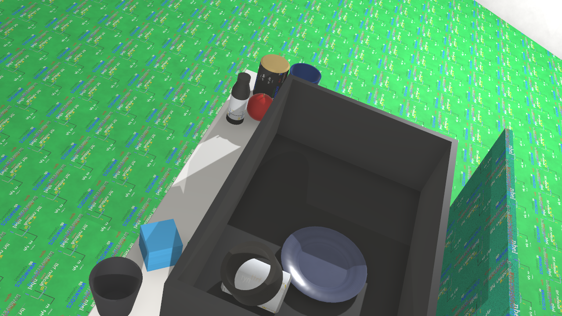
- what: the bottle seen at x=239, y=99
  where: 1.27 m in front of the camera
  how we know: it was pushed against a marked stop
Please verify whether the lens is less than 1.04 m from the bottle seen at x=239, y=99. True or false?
false
